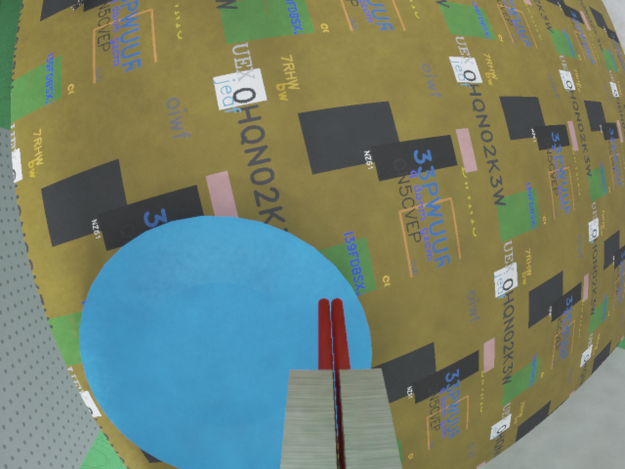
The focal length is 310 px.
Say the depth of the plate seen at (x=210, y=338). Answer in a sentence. I'd say 8.9 inches.
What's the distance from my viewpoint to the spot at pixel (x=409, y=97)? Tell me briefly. Somewhere near 9.9 inches.
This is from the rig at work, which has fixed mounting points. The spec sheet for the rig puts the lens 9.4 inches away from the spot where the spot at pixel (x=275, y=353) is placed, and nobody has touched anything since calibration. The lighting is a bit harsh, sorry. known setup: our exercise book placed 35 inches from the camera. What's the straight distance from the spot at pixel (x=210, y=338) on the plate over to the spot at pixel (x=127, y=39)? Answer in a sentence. I get 10.4 inches.
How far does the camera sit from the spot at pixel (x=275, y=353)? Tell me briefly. According to the information above, 9.4 inches.
